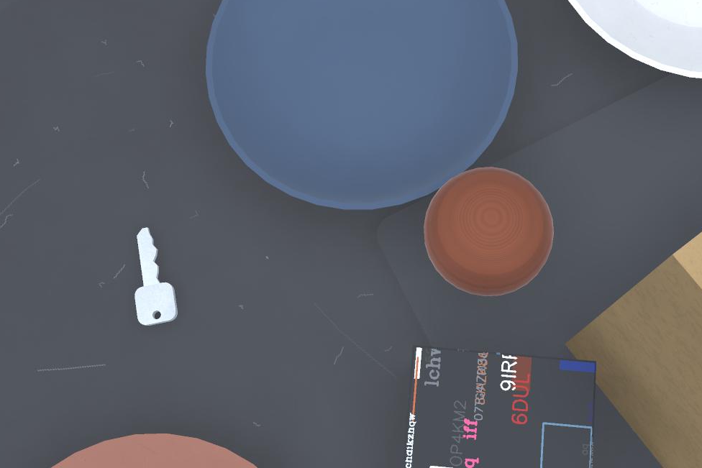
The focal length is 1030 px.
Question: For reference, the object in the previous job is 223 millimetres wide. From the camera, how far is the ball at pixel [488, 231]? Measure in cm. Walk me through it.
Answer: Real size ~ 5.5 cm
Opposite edges: (434, 195), (542, 267)
Size in the image = sqrt((542 - 434)**2 + (267 - 195)**2) = 130 px
Distance = focal length * real size / size in the image = 1030 * 5.5 / 130 = 43.6 cm
